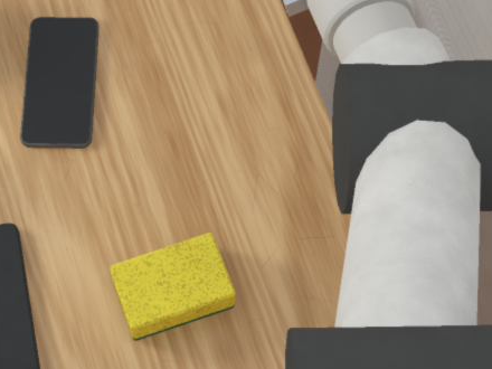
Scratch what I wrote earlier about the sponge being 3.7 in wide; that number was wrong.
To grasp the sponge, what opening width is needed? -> 3.9 in
